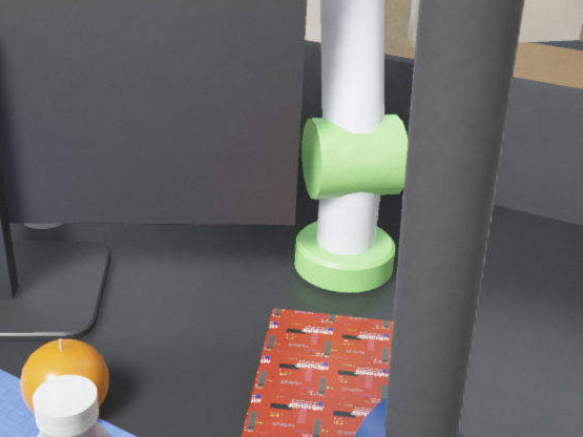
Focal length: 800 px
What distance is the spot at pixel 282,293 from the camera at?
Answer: 825 millimetres
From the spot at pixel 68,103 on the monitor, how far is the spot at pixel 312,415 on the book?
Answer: 344 millimetres
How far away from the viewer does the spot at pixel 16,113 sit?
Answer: 712 millimetres
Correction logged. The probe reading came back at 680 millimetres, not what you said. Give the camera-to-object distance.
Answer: 680 millimetres
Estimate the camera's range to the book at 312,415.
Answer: 602 millimetres
